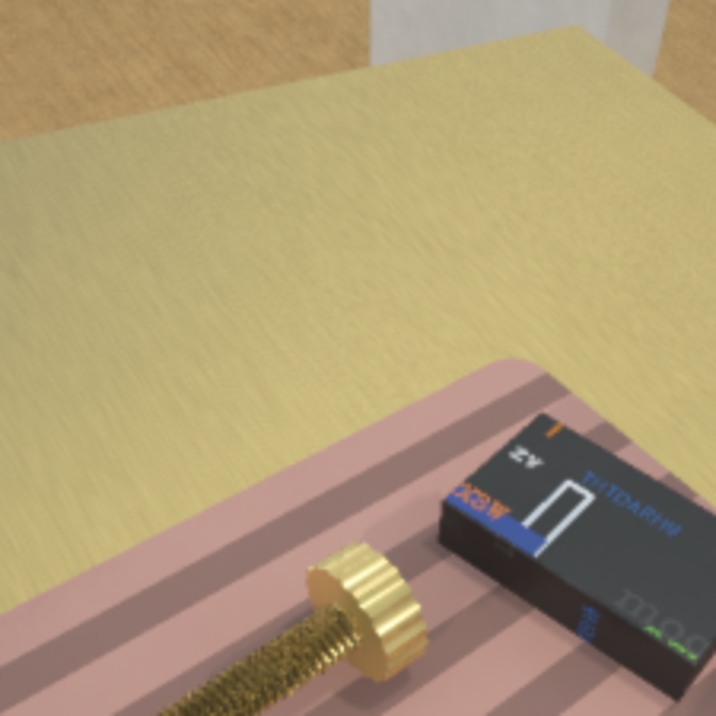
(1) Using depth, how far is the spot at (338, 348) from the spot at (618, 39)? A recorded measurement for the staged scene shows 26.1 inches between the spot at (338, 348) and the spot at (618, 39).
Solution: 26.1 inches
